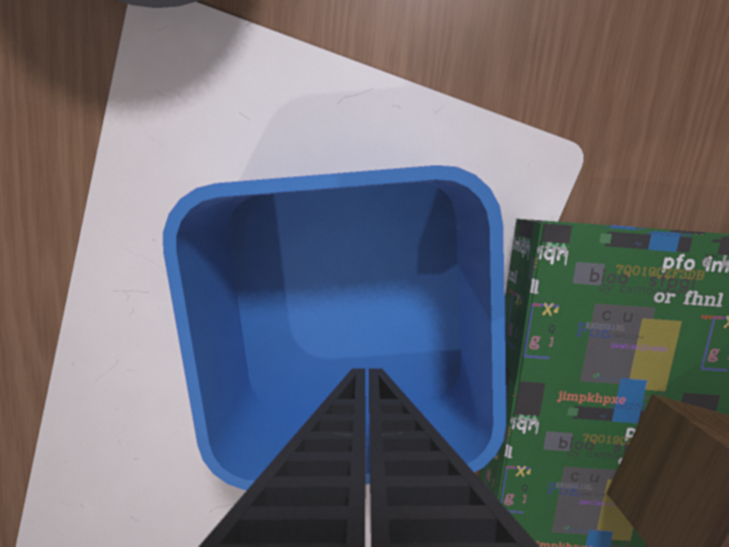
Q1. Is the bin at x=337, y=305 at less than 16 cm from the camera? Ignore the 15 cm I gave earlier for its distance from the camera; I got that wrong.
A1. No

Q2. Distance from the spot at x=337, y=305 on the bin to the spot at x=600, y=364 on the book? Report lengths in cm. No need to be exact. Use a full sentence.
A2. In the real scene, the spot at x=600, y=364 on the book and the spot at x=337, y=305 on the bin are separated by 11 cm, point to point.

